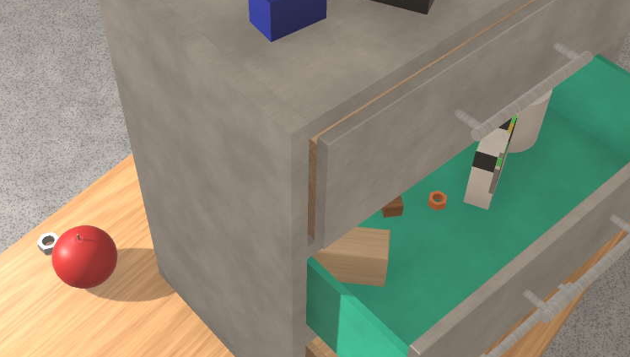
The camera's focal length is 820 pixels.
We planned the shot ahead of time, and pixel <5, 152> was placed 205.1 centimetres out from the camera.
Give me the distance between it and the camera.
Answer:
The distance from the camera to pixel <5, 152> is 205.1 centimetres.
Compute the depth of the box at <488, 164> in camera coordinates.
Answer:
Relative to the camera, the box at <488, 164> sits at a depth of 88.1 centimetres.
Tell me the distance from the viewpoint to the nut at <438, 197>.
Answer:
Measured from the camera, the nut at <438, 197> is 93.8 centimetres away.
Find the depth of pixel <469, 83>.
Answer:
Measured from the camera, pixel <469, 83> is 70.8 centimetres away.
